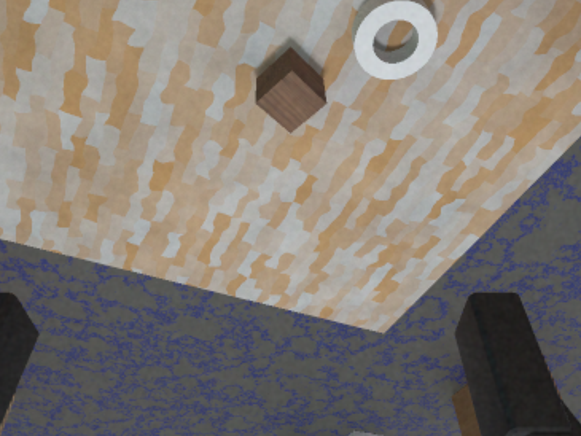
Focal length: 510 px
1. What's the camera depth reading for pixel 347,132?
427 mm
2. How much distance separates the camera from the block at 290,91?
358 mm
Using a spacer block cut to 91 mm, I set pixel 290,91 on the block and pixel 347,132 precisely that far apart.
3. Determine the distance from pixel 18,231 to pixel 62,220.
52 mm
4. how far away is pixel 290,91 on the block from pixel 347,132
91 mm
